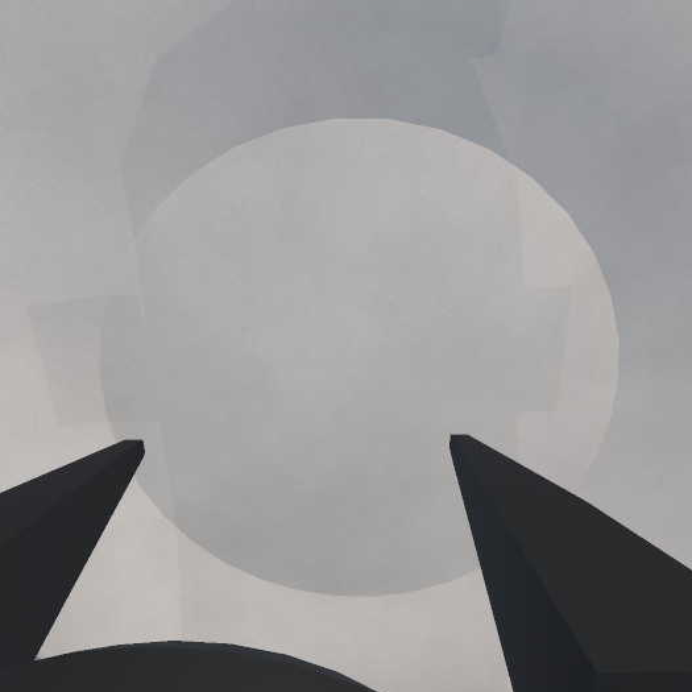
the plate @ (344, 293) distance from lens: 137 mm
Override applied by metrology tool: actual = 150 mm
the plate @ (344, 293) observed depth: 150 mm
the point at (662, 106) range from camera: 123 mm
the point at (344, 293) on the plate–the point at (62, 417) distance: 99 mm
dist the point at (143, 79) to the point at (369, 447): 123 mm
